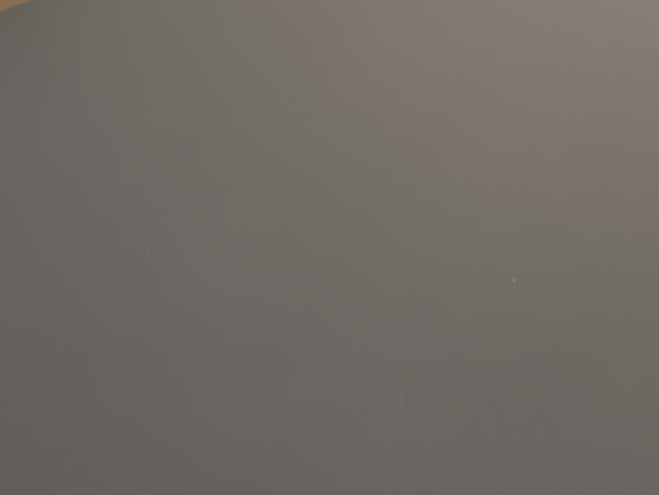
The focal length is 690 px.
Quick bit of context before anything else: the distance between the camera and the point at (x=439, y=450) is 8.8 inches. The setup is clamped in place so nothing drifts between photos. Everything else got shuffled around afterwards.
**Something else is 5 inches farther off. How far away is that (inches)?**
13.8

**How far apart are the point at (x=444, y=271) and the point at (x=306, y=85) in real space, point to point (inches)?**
2.8

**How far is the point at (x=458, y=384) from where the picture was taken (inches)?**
8.7

